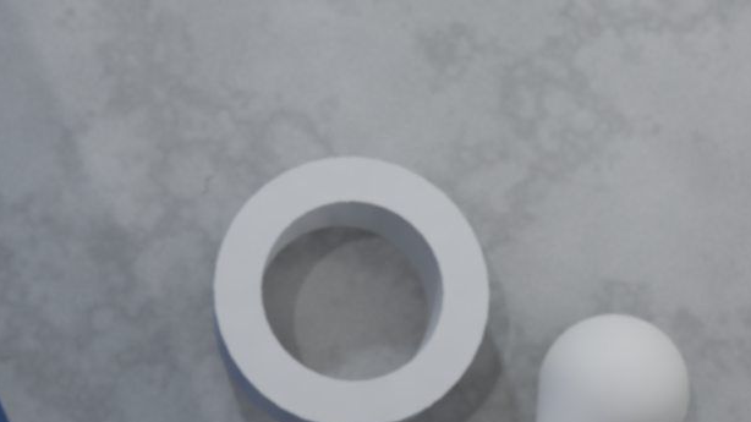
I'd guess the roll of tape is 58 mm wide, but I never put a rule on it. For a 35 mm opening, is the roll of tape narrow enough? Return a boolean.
false
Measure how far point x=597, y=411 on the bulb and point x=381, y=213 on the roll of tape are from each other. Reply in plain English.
The straight-line distance between point x=597, y=411 on the bulb and point x=381, y=213 on the roll of tape is 52 mm.
